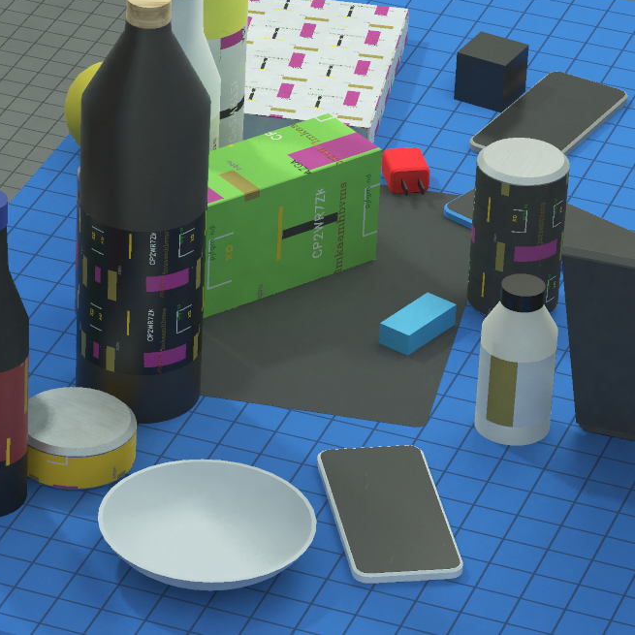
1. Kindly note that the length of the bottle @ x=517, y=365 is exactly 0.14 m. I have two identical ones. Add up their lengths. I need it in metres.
It works out to 0.28 m.
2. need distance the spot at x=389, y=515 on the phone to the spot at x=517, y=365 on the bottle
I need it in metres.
0.17 m
